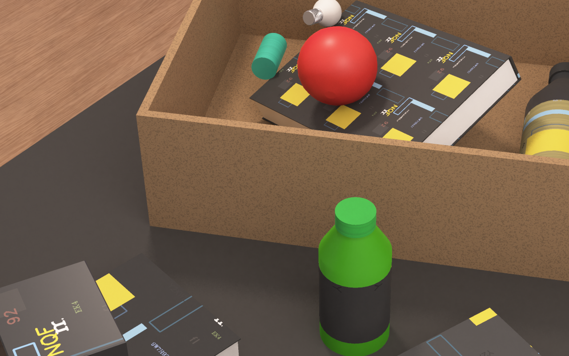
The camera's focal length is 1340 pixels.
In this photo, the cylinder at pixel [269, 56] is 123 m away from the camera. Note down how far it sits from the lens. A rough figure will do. It looks closer to 123 cm, so I'd double-check that 123 m.
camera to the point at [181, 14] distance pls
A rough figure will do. 258 cm
